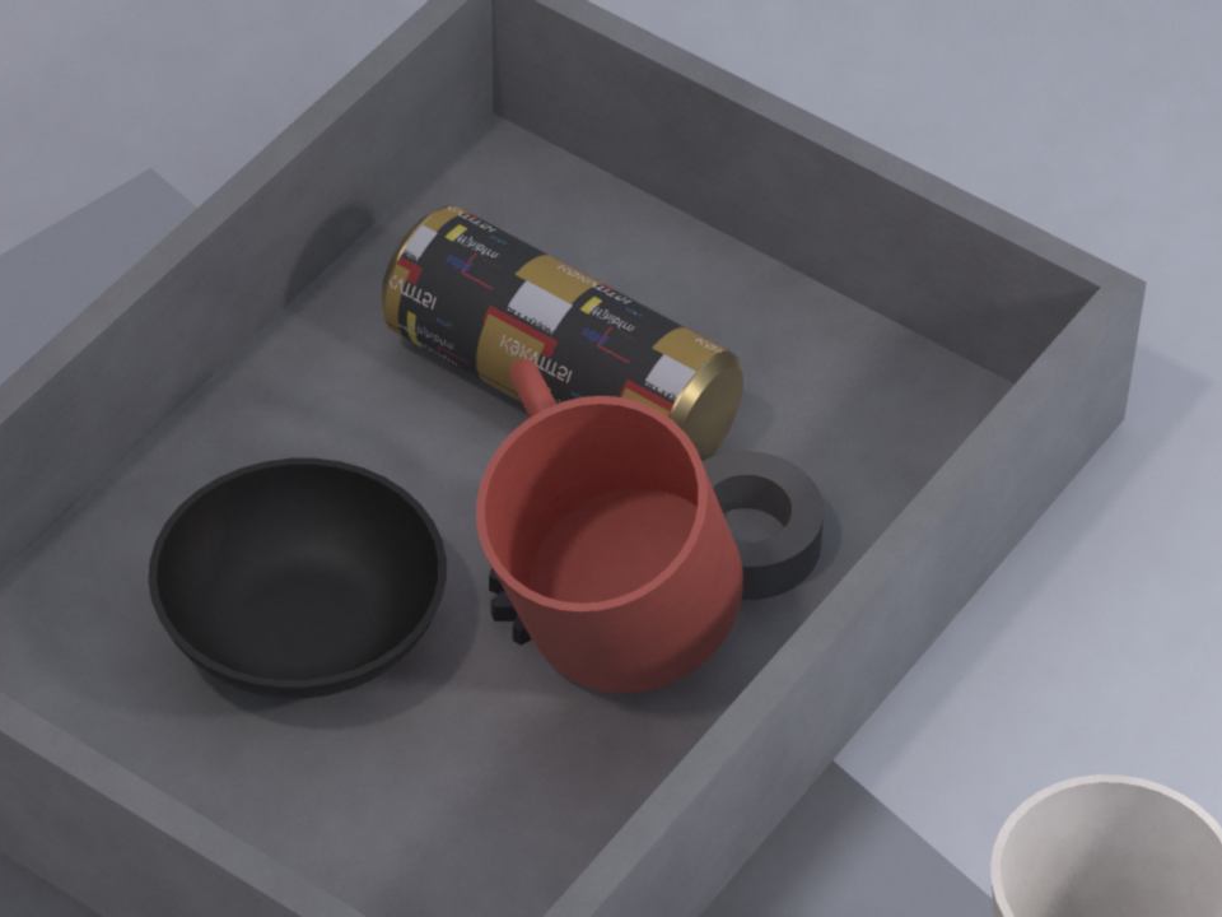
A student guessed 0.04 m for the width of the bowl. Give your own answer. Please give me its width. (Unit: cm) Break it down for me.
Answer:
Distance from the camera ~ 147.2 cm
Endpoints: (148, 578), (446, 578)
Size in the image = 446 - 148 = 298 px
Focal length ~ 4180 px
Physical size = distance from the camera * size in the image / focal length = 147.2 * 298 / 4180 = 10.5 cm
